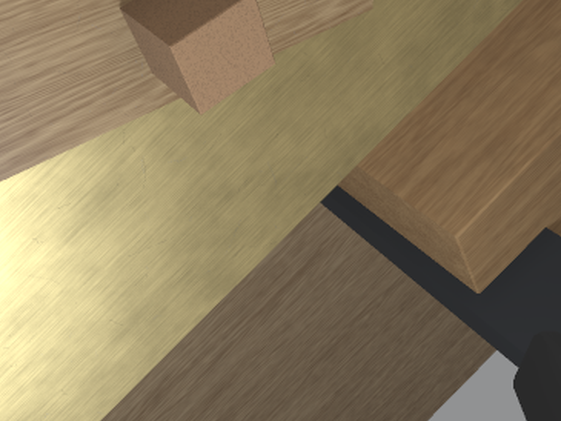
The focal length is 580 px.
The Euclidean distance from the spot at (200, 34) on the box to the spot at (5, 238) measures 9 inches.
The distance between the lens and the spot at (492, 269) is 49 inches.
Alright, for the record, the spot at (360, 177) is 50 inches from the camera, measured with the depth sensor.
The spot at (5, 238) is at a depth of 17 inches.
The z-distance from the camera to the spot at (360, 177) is 50 inches.
